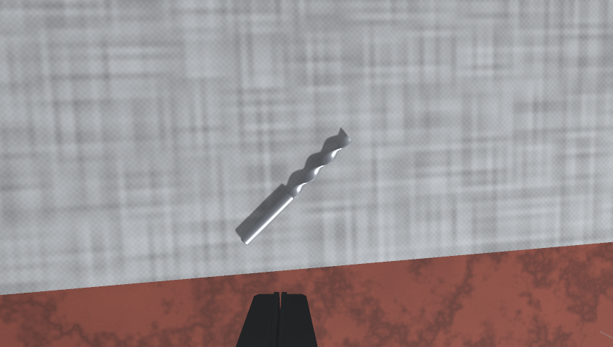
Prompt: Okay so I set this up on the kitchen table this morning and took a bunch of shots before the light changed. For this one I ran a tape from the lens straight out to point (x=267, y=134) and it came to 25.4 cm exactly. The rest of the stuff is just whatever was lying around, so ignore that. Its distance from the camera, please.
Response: 25.4 cm

